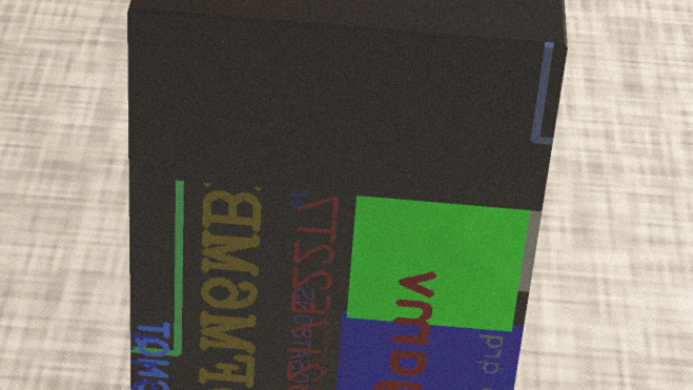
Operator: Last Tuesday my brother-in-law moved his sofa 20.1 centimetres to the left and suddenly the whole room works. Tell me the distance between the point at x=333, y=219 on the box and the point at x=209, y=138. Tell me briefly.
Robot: 3.4 centimetres or so.
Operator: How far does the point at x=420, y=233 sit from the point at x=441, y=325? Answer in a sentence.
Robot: It's about 2.7 centimetres.
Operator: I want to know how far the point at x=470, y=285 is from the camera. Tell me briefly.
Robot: 42.9 centimetres, roughly.
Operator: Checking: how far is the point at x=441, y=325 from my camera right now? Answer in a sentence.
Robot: It's about 43.7 centimetres away.
